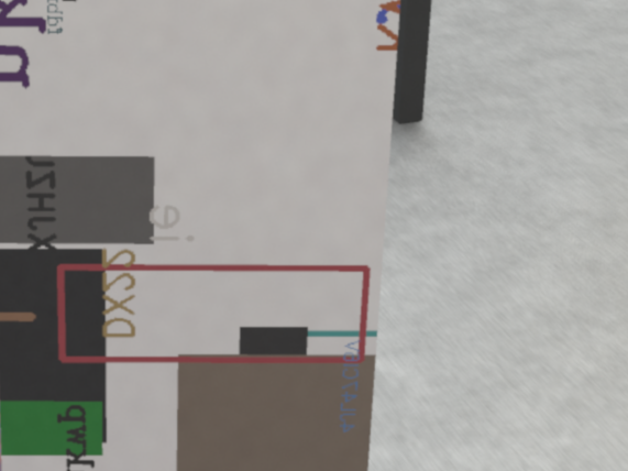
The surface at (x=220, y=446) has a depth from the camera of 260 mm.
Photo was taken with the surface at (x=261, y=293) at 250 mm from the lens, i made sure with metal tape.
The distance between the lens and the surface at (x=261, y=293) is 250 mm.
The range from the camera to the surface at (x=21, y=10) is 228 mm.
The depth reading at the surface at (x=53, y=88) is 233 mm.
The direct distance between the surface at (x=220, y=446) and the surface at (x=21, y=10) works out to 74 mm.
